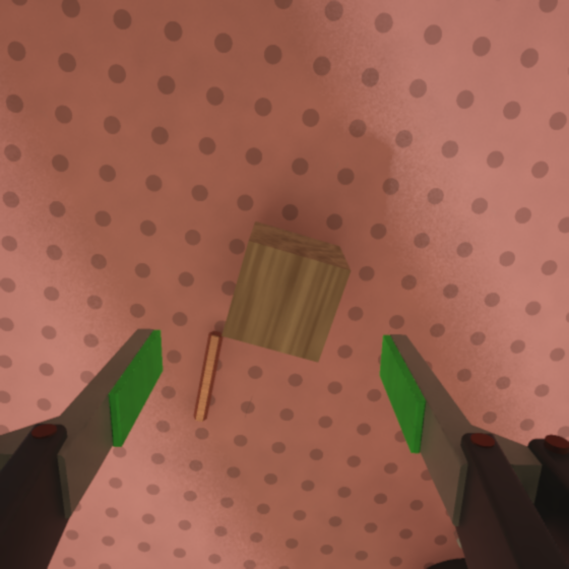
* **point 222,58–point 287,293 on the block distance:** 0.124 m
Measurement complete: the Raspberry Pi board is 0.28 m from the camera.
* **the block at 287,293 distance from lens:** 0.228 m
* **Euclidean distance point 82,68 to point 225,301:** 0.143 m
